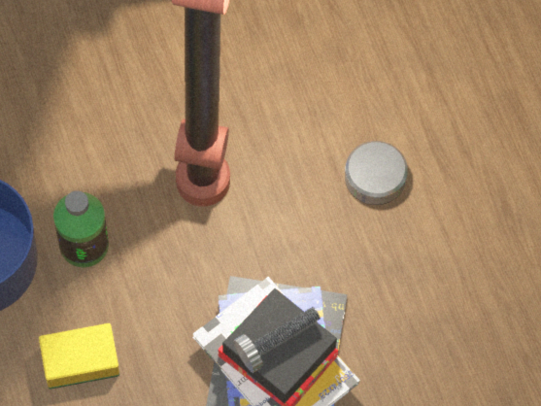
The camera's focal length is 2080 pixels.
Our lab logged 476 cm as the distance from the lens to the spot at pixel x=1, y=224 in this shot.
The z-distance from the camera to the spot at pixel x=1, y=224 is 476 cm.
